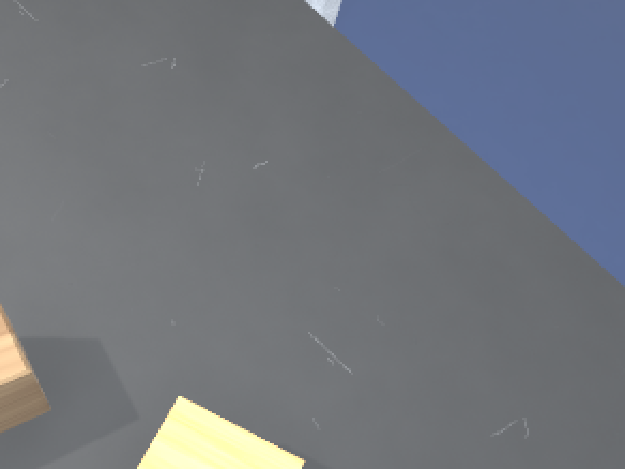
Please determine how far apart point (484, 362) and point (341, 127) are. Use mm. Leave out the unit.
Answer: 166
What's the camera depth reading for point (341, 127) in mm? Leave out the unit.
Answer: 371
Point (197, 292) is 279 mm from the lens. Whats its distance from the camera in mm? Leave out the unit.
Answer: 279
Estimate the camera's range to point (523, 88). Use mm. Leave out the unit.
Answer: 1758
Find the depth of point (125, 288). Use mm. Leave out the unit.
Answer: 270
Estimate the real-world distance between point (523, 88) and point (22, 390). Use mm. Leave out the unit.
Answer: 1754
